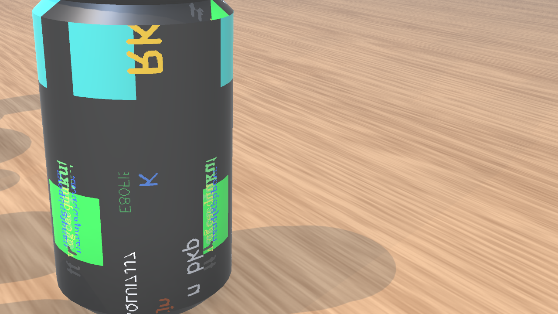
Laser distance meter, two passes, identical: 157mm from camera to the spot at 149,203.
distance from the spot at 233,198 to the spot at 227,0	552mm
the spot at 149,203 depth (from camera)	157mm
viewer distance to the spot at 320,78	425mm
